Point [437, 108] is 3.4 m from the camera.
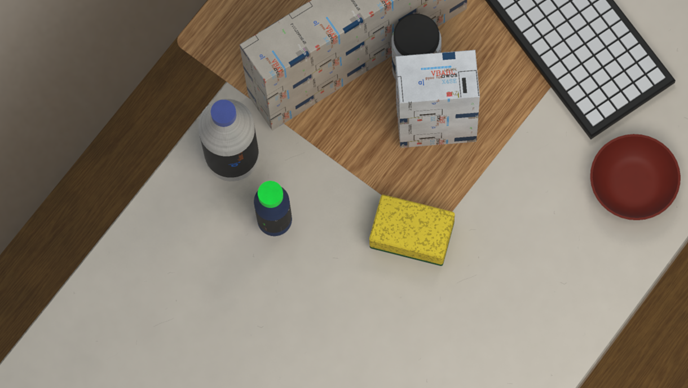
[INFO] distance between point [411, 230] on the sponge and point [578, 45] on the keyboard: 0.3 m.
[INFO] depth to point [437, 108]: 3.4 m.
